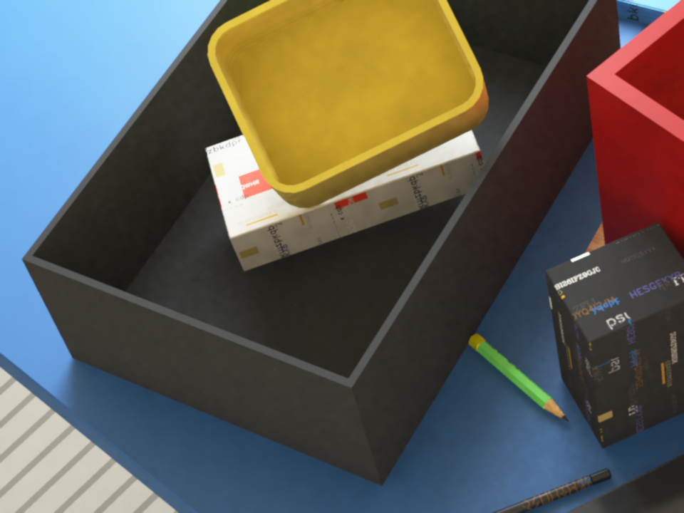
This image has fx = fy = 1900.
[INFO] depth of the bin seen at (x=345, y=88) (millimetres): 1322
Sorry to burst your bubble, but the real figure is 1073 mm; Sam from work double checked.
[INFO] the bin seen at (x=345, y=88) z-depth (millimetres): 1073
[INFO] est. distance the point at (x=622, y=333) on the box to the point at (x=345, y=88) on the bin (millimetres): 231
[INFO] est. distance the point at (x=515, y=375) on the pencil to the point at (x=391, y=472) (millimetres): 87
